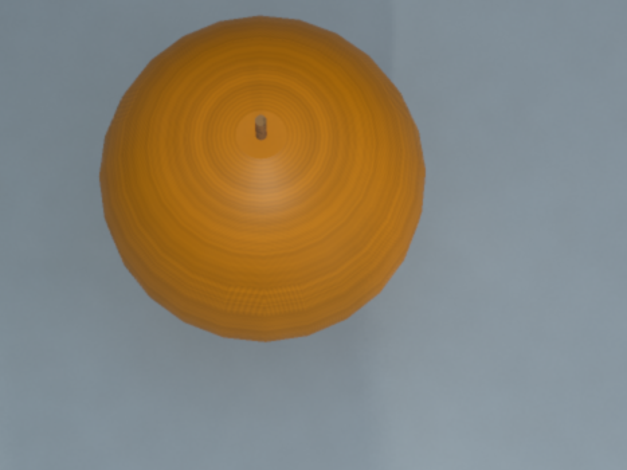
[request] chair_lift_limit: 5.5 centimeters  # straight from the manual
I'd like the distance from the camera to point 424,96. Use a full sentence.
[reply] The camera is separated from point 424,96 by 48.2 centimeters.
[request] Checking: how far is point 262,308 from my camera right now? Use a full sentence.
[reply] The range from the camera to point 262,308 is 41.4 centimeters.
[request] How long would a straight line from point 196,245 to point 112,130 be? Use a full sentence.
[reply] As the crow flies, point 196,245 to point 112,130 is 3.8 centimeters.
